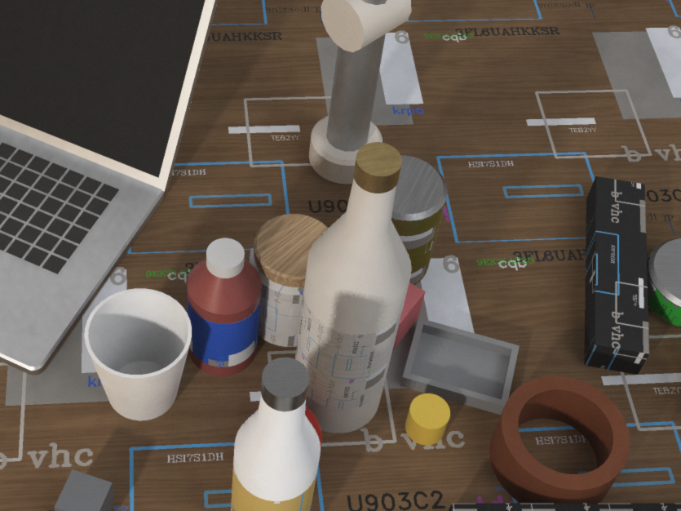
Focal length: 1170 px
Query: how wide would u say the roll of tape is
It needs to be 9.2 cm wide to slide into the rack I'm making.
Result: 10.8 cm.
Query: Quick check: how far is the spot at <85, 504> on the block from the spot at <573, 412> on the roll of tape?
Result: 40.8 cm.
